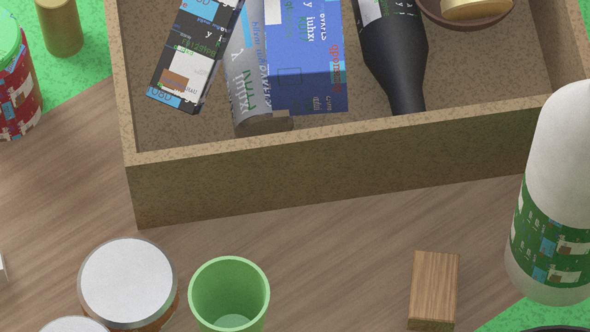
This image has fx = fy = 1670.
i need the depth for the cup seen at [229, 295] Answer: 1.4 metres
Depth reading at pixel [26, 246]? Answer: 1.46 metres
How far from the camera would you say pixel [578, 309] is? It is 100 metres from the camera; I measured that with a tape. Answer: Roughly 1.43 metres. The 100 metres figure must have the wrong number or unit.
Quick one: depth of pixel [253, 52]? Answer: 1.48 metres
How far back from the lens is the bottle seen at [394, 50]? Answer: 1.48 metres
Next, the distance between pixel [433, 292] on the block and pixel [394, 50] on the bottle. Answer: 0.22 metres
